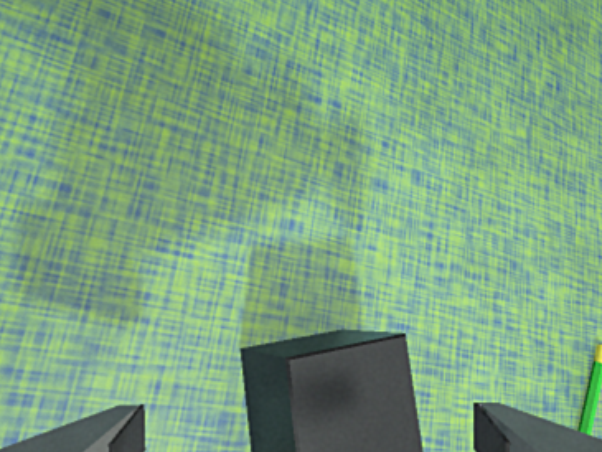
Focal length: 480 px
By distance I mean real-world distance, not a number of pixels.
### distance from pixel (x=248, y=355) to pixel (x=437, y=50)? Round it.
The distance is about 21 centimeters.

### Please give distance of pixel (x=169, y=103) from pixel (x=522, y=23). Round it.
roughly 26 centimeters

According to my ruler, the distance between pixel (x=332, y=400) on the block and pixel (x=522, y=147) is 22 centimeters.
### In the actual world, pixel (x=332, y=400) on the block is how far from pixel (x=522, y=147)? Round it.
I get 22 centimeters.

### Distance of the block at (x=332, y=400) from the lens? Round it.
It's 17 centimeters away.

